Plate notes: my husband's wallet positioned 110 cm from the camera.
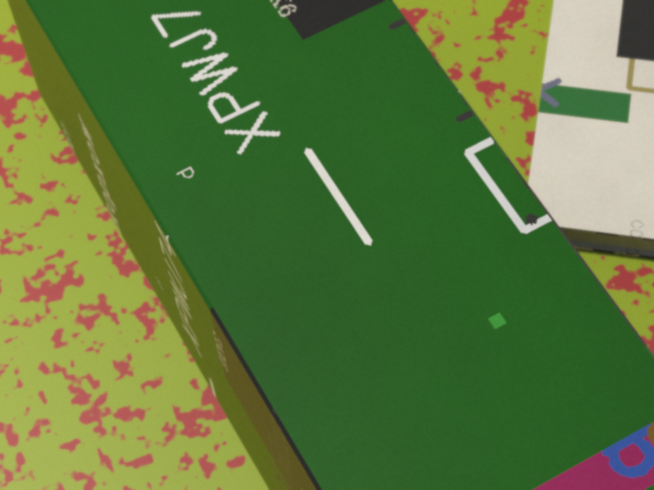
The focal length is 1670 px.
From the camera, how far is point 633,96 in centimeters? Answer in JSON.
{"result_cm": 41.2}
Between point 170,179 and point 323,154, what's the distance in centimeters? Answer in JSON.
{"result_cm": 3.2}
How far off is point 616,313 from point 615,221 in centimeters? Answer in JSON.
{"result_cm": 7.9}
